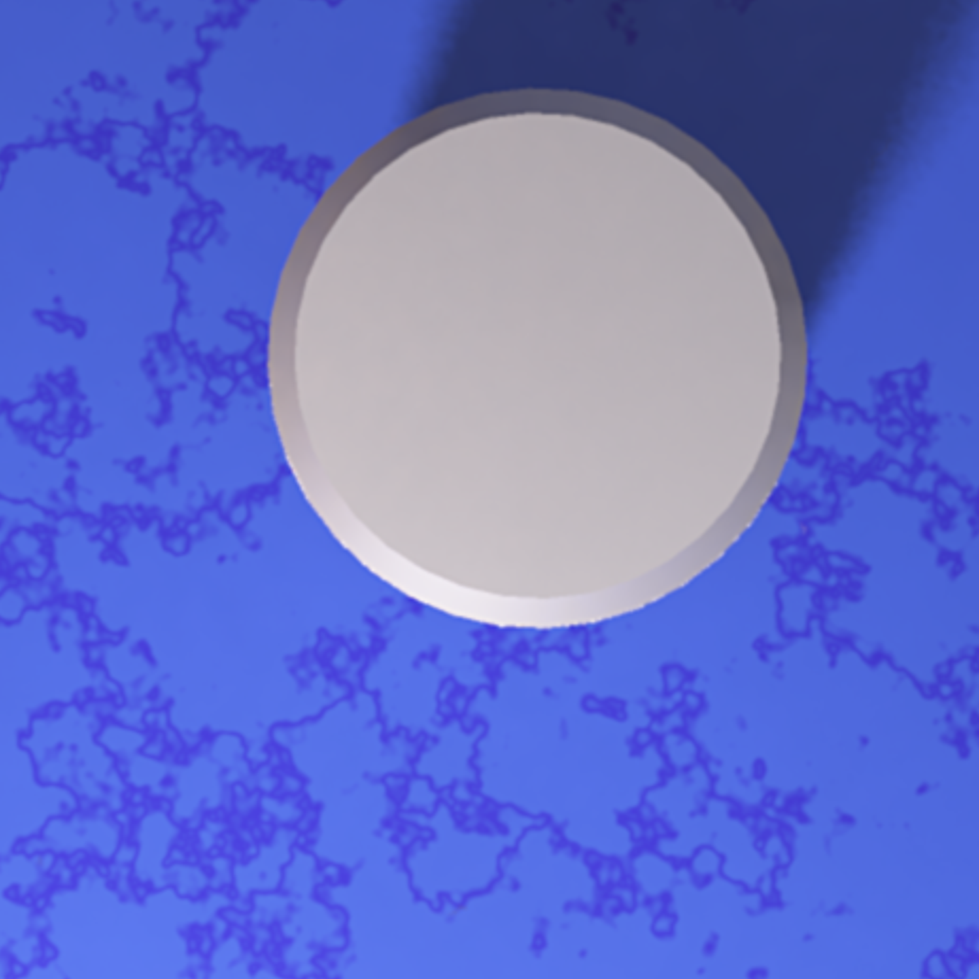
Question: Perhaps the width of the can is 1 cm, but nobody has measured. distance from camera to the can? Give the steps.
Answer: Real size ~ 7.3 cm
Endpoints: (297, 477), (776, 238)
Size in the image = sqrt((776 - 297)**2 + (477 - 238)**2) = 535 px
Focal length ~ 2770 px
Depth = focal length * real size / size in the image = 2770 * 7.3 / 535 = 37.8 cm
